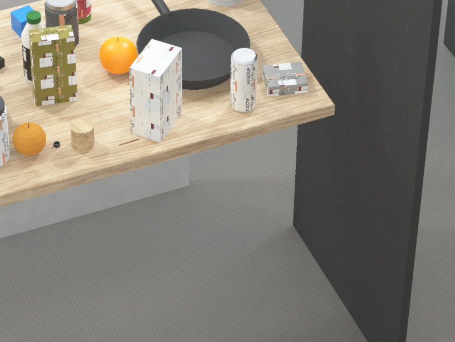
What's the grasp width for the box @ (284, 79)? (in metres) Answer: 0.09
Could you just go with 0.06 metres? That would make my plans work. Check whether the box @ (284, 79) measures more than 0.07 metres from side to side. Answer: Yes.
